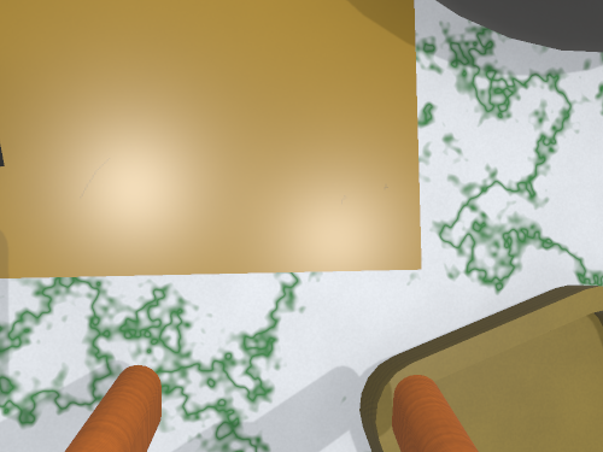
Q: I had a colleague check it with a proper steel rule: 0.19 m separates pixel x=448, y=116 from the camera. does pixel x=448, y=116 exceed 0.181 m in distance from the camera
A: Yes
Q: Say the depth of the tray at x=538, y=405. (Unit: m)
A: Around 0.186 m
